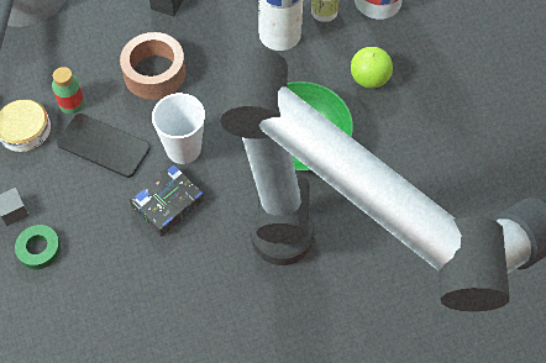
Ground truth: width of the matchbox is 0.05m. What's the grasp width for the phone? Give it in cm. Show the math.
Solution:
Distance: about 145.2 cm
Edges: (95, 163), (112, 126)
Apparent size = sqrt((112 - 95)^2 + (163 - 126)^2) = 41 px
Focal length: about 890 px
Actual size = distance * apparent size / focal length = 145.2 * 41 / 890 = 6.7 cm
